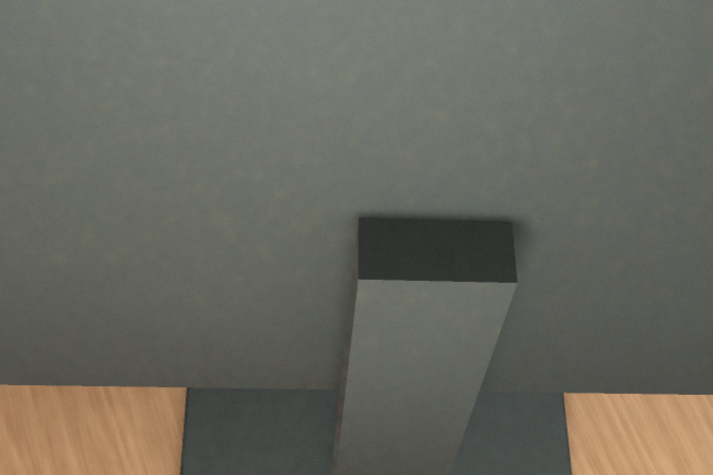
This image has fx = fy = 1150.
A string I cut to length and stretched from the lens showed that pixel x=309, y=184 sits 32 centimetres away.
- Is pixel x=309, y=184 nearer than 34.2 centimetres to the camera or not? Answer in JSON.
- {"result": true}
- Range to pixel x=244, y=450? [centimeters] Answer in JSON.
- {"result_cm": 52.6}
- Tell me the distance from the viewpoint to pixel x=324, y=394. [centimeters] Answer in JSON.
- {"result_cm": 54.3}
